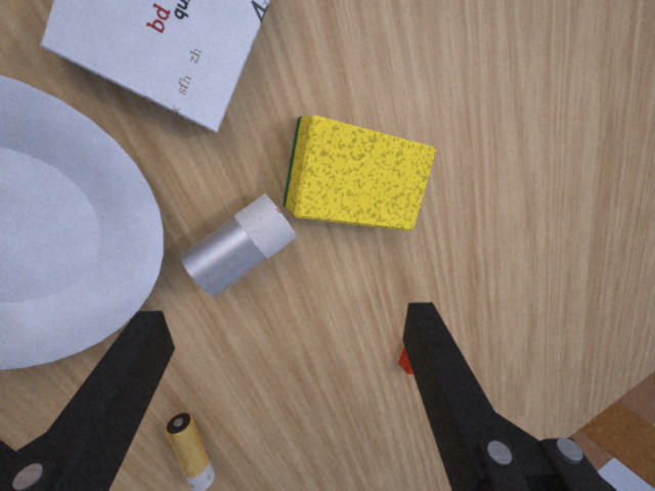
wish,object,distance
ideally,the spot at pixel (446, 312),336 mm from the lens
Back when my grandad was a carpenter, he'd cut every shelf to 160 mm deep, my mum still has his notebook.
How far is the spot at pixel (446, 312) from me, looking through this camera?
314 mm
